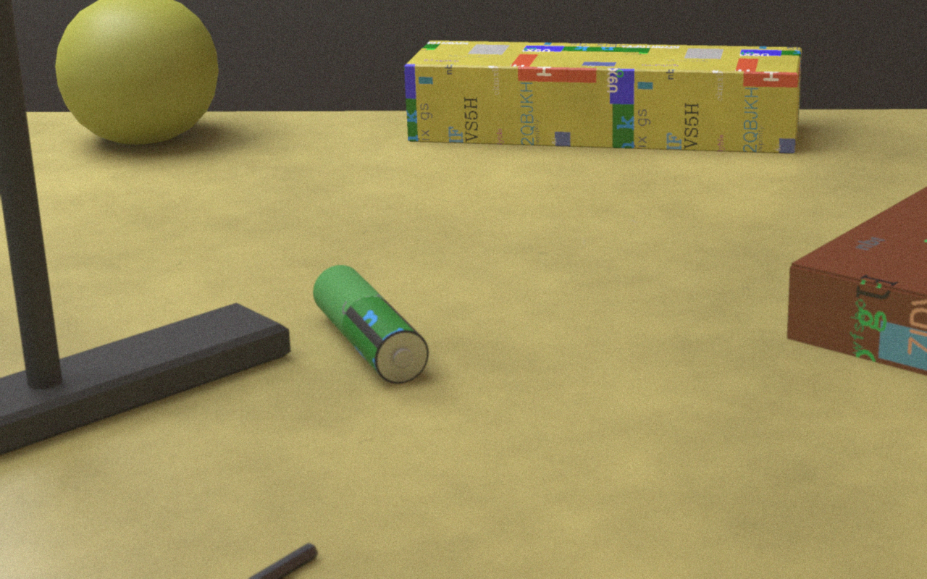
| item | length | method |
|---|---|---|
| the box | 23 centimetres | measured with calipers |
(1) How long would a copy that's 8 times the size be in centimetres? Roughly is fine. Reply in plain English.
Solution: Going by the figure you gave, it's 184 centimetres.
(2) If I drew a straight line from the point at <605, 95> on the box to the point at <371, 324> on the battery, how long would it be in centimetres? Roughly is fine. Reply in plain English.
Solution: 33 centimetres
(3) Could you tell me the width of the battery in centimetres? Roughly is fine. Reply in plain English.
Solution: 2 centimetres wide.
